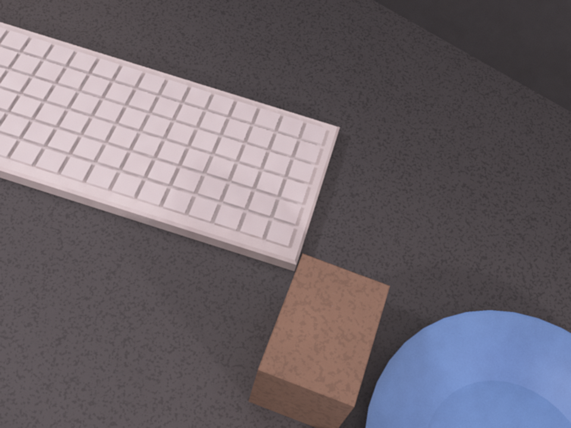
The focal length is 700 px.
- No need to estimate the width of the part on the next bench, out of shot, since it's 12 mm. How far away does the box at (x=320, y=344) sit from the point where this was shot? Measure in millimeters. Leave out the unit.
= 403
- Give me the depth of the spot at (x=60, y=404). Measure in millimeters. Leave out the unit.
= 427
